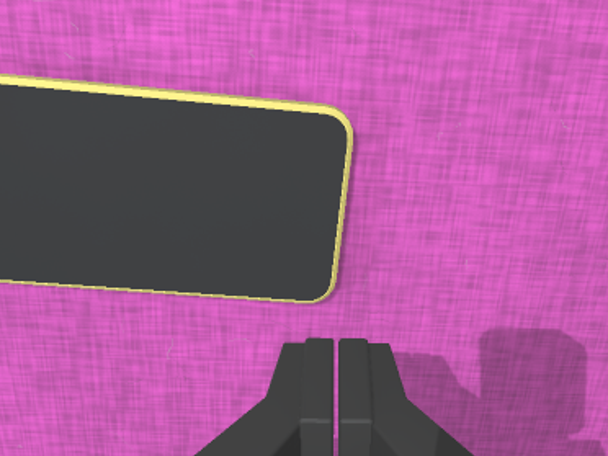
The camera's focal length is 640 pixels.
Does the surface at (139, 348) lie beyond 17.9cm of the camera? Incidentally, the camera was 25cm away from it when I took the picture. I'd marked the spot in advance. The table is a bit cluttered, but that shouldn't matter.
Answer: yes
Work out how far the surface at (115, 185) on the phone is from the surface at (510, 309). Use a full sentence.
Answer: A straight line from the surface at (115, 185) on the phone to the surface at (510, 309) would be 15.4cm long.
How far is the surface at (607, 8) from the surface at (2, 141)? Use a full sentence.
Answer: In the real scene, the surface at (607, 8) and the surface at (2, 141) are separated by 20cm, point to point.
